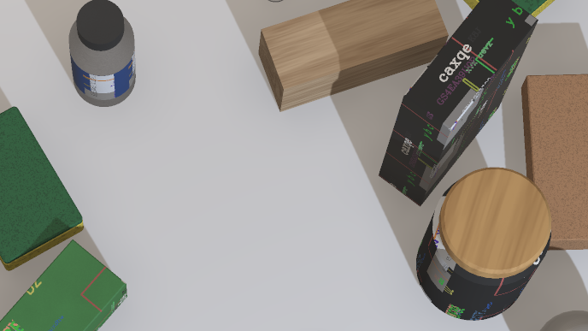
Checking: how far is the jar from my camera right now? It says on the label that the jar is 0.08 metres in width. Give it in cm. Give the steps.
Physical size ≈ 8.0 cm (as stated)
Edges: (434, 212), (531, 274)
Apparent size = √((531 - 434)² + (274 - 212)²) = 115 px
Focal length ≈ 2260 px
Depth = focal length · physical size / apparent size = 2260 · 8.0 / 115 = 157.2 cm
